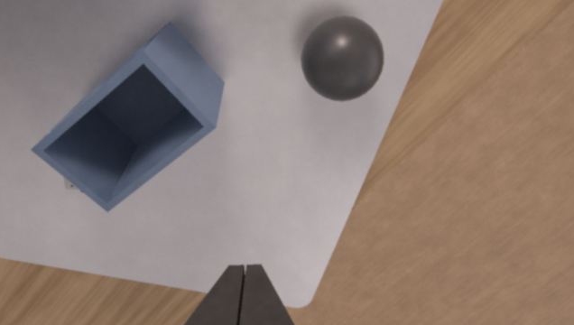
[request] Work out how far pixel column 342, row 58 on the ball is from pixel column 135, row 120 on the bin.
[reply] 167 millimetres
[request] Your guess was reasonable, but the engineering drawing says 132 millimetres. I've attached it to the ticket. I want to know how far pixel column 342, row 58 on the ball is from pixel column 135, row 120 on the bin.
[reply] 132 millimetres
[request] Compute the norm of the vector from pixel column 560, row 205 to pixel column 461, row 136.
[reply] 329 millimetres
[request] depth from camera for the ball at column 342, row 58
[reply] 218 millimetres
